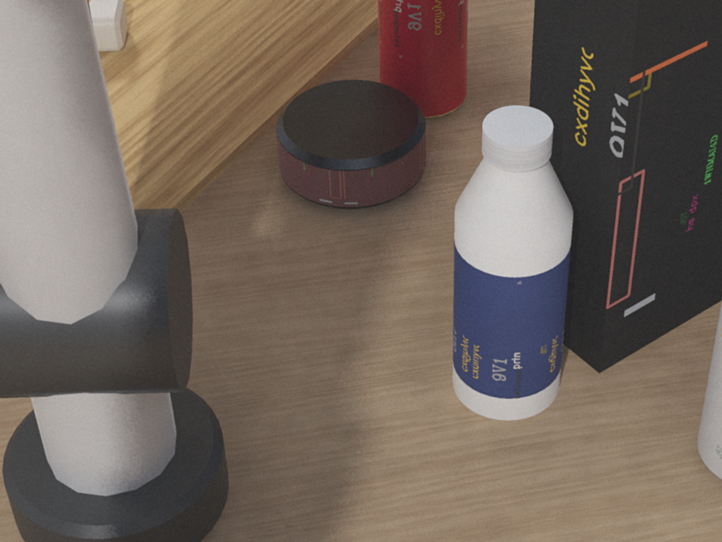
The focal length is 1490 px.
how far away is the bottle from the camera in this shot about 65.6 centimetres
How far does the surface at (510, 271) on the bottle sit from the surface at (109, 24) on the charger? about 39.2 centimetres
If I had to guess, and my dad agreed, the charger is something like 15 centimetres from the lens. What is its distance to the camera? about 93.1 centimetres
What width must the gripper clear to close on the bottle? about 5.1 centimetres
